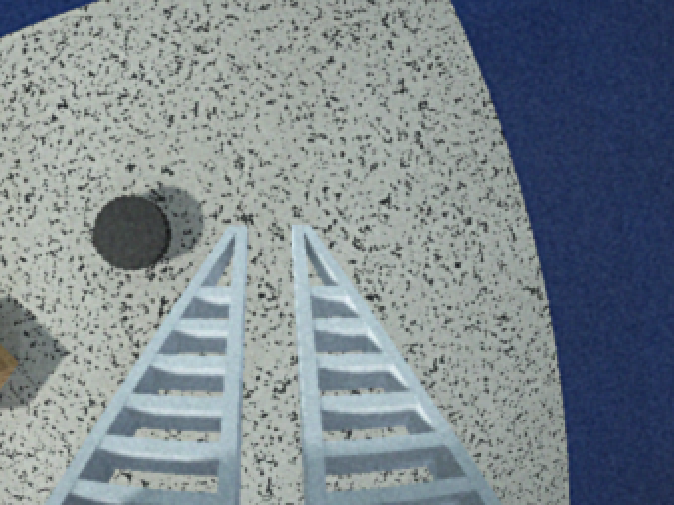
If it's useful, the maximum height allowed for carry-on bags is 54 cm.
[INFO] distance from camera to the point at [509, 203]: 30.8 cm.
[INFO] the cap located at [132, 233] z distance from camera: 23.2 cm.
